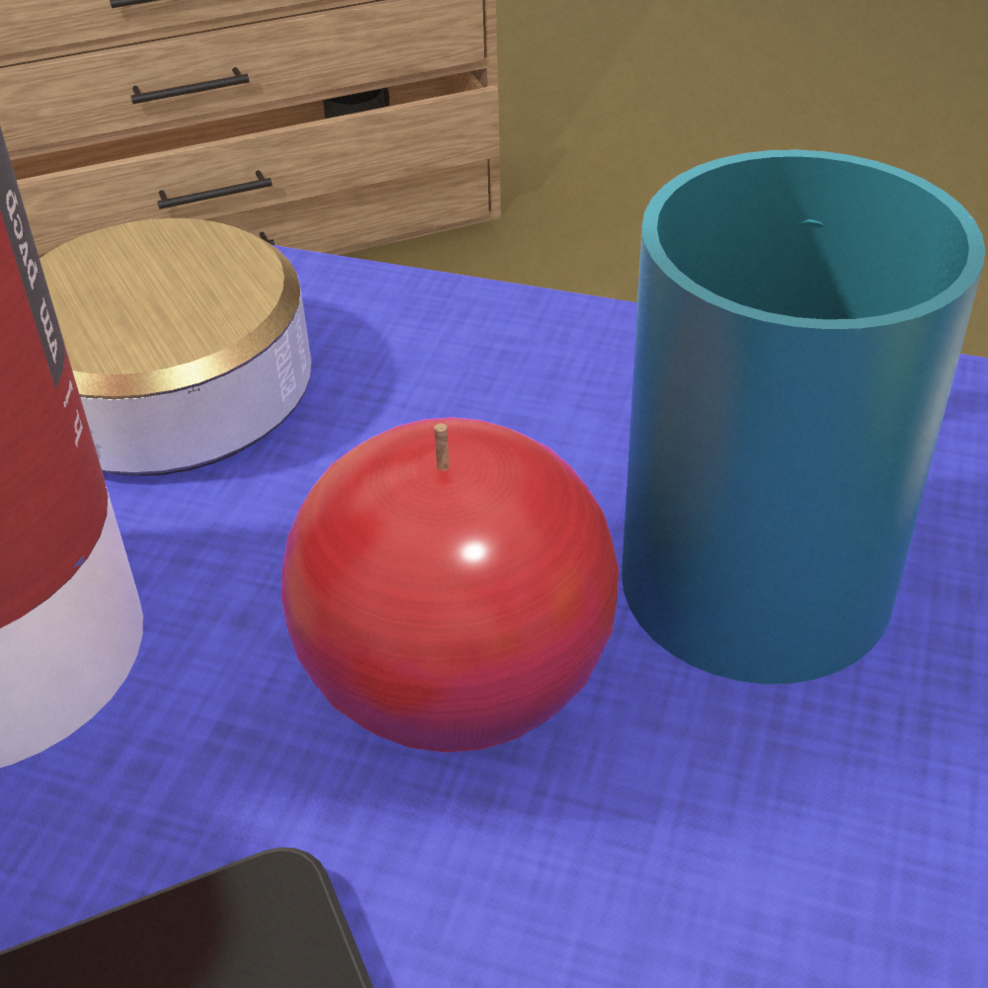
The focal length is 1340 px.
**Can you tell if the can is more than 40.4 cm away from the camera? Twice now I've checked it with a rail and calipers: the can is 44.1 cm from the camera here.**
yep

